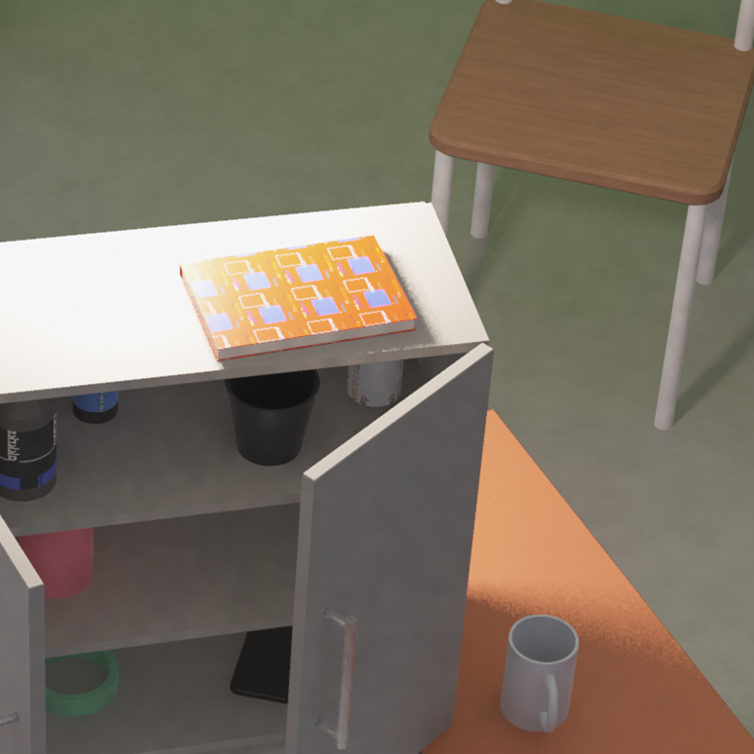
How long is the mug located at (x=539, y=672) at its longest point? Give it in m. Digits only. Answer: 0.12
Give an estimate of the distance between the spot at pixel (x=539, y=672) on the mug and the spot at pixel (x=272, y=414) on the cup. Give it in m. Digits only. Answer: 0.44
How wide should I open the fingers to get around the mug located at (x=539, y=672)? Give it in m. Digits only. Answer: 0.07
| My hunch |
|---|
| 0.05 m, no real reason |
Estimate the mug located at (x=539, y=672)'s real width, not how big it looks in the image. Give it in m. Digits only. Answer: 0.07
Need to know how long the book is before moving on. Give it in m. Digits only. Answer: 0.19
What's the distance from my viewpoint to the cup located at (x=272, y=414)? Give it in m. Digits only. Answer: 2.82
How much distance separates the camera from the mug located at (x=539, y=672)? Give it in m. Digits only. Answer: 3.05
